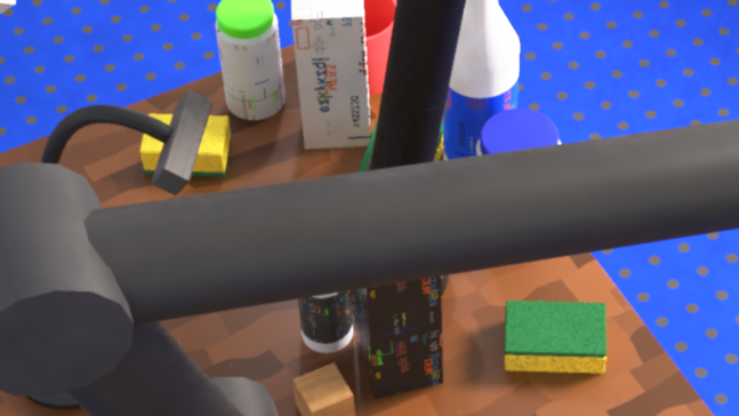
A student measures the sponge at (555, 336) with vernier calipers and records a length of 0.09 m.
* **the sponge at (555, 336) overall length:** 0.09 m
